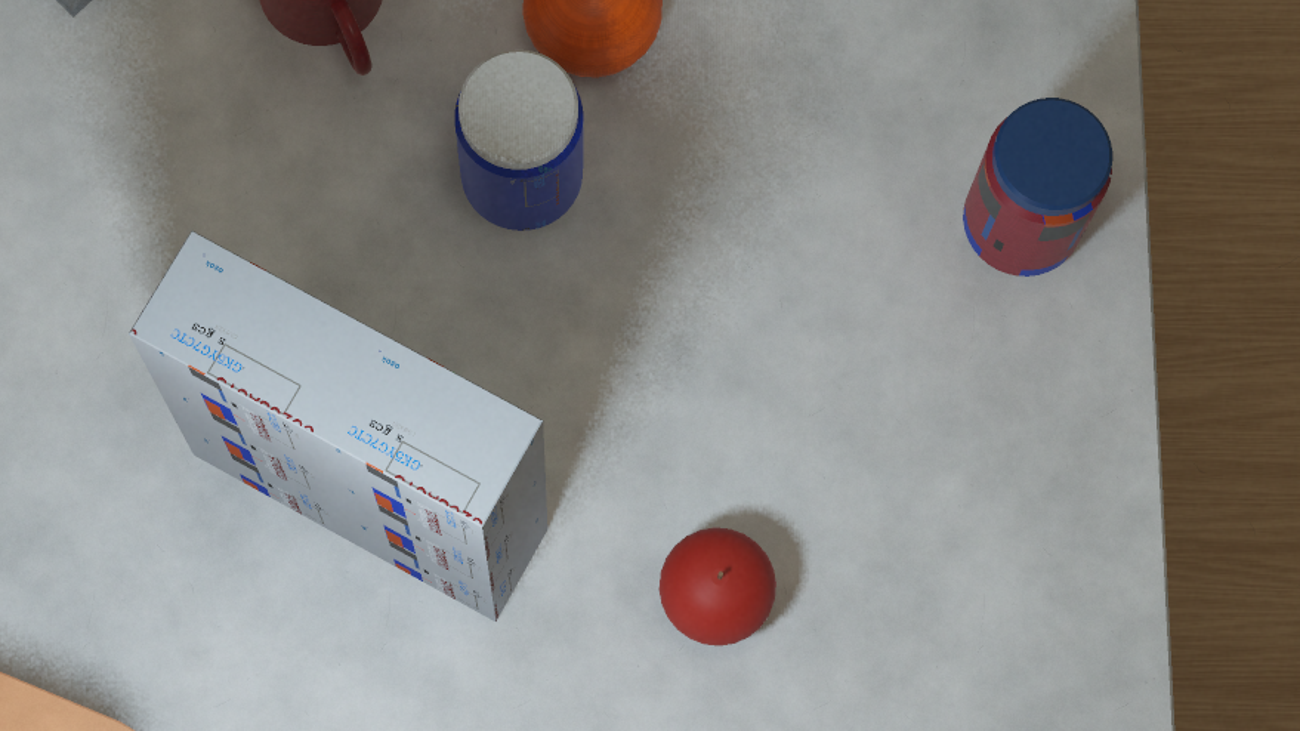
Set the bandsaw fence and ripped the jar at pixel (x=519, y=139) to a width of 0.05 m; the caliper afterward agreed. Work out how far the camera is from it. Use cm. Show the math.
True size = 5.0 cm (given)
Edges: (457, 140), (581, 140)
Apparent size = 581 - 457 = 124 px
Focal length: about 3240 px
Depth = focal length * true size / apparent size = 3240 * 5.0 / 124 = 130.6 cm
